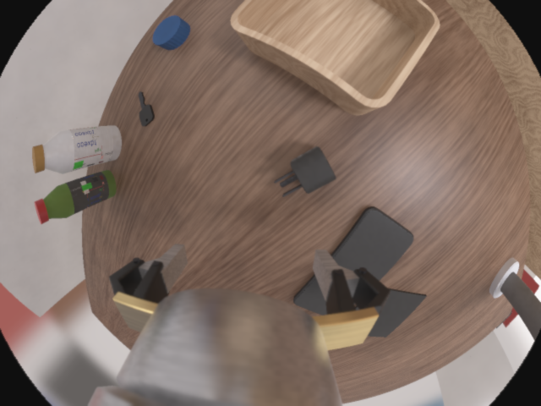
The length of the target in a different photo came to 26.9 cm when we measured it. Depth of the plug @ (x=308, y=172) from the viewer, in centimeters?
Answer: About 12.7 cm
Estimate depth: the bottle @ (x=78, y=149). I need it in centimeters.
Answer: About 12.2 cm
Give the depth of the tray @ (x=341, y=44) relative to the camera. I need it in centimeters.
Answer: About 11.2 cm
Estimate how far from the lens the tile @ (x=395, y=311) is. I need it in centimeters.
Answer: About 19 cm
